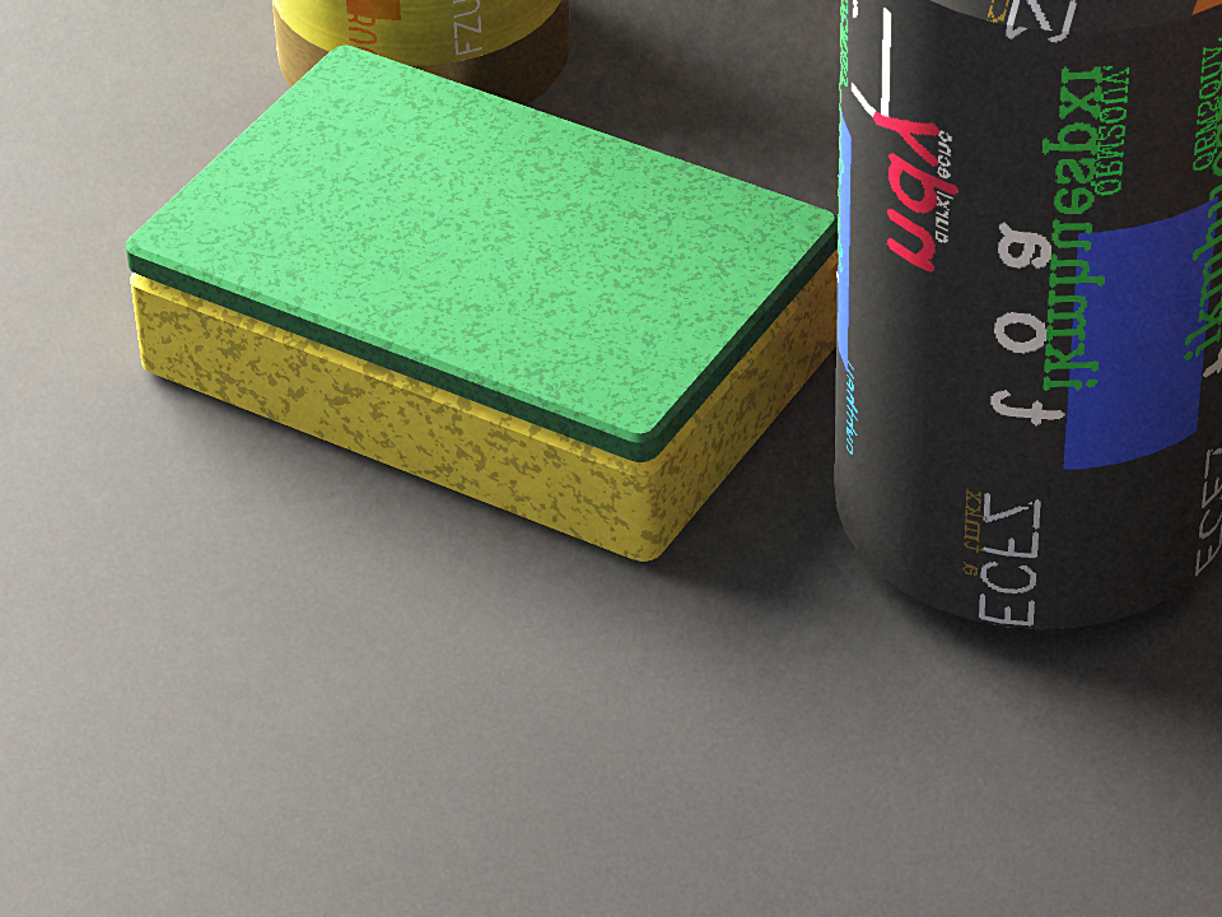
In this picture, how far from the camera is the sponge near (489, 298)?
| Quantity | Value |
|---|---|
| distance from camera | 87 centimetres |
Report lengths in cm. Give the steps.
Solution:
Distance from the camera ≈ 87.0 cm (as stated)
Answer: 87.0 cm
